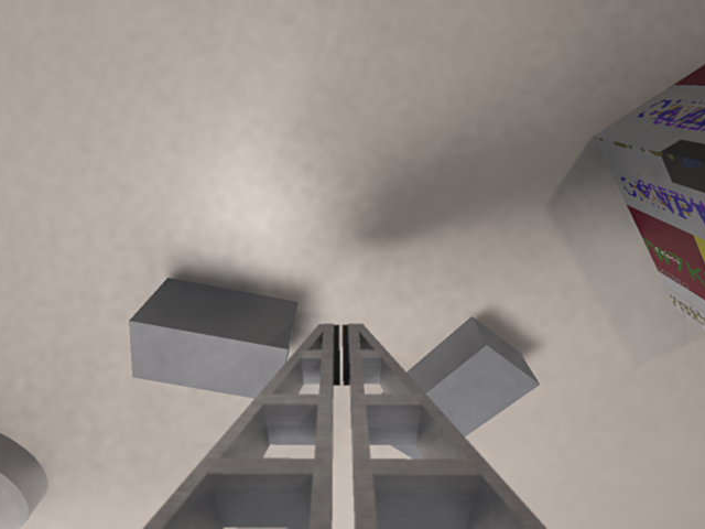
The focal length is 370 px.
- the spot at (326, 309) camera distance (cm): 18
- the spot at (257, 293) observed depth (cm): 17
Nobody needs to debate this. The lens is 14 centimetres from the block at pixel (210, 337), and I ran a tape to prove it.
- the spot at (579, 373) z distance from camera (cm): 19
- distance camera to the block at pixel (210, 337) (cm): 14
